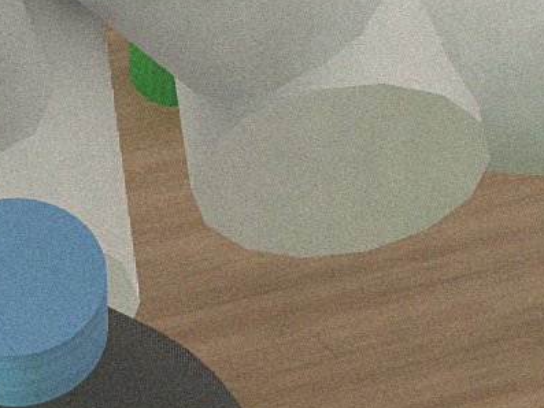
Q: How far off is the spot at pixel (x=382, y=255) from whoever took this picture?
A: 801 millimeters
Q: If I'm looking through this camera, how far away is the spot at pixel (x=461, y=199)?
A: 708 millimeters
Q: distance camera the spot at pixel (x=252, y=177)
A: 685 millimeters
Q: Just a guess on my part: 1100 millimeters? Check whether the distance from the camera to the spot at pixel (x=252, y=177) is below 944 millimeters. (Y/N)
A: Y
